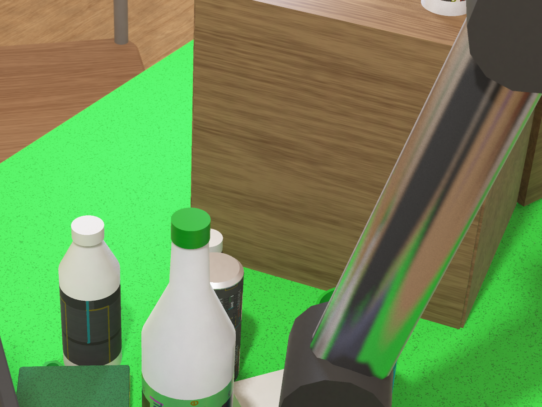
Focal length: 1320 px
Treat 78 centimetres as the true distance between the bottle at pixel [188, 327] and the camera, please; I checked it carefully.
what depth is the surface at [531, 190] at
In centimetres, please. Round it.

117 centimetres.

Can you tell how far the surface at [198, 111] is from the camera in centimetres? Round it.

102 centimetres.

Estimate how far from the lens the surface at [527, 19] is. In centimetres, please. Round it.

62 centimetres.

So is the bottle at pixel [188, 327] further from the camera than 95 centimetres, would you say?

No.

